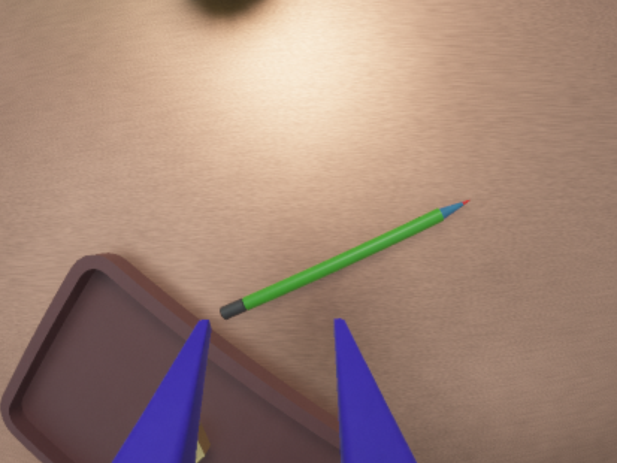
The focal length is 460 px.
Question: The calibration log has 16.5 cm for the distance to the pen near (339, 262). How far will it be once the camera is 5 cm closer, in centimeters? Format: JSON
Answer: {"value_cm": 11.5}

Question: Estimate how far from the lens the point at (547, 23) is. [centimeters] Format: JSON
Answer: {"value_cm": 16.3}

